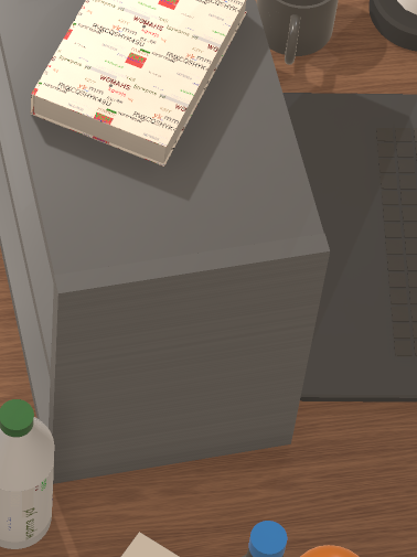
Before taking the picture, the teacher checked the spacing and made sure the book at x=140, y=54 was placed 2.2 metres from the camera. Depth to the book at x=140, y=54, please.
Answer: 2.2 metres.
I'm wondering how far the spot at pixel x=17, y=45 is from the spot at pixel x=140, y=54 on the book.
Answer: 0.11 metres.
